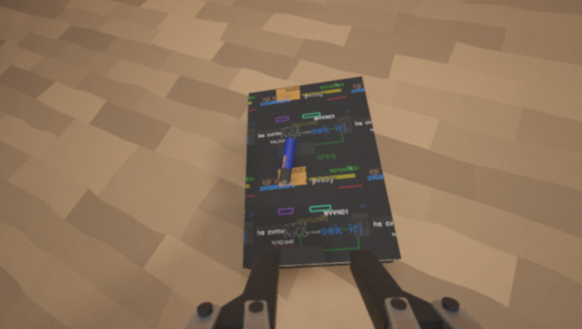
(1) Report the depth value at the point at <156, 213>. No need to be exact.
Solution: That's 30 centimeters.
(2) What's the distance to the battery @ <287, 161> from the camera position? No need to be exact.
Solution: Its depth is about 25 centimeters.
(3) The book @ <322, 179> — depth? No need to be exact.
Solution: 24 centimeters, roughly.
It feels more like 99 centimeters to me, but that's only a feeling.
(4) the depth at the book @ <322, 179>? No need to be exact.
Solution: It's roughly 24 centimeters from the lens.
